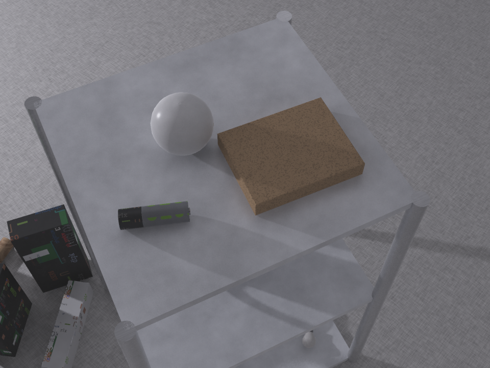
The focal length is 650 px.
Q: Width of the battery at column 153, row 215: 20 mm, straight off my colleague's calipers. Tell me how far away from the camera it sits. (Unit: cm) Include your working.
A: True size = 2.0 cm (from the question)
Edges: (153, 205), (155, 225)
Apparent size = sqrt((155 - 153)^2 + (225 - 205)^2) = 20 px
Depth = focal length * true size / apparent size = 650 * 2.0 / 20 = 65.0 cm
